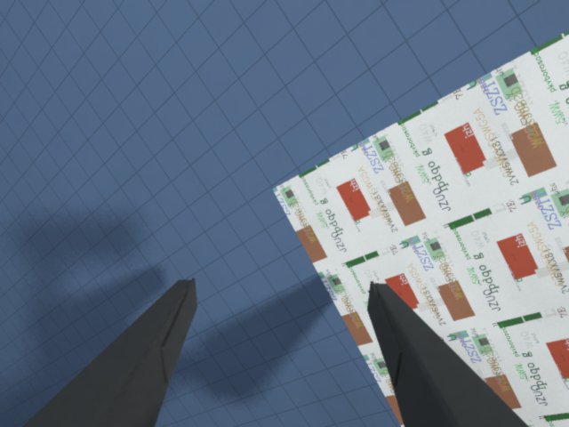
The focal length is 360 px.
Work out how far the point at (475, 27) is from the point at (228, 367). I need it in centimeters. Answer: My estimate is 22.1 centimetres.
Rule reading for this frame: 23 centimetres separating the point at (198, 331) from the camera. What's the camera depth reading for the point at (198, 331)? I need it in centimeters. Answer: According to the information above, 23 centimetres.
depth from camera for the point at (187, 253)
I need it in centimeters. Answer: Depth: 21.5 centimetres.
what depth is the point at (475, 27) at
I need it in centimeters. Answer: Depth: 13.5 centimetres.
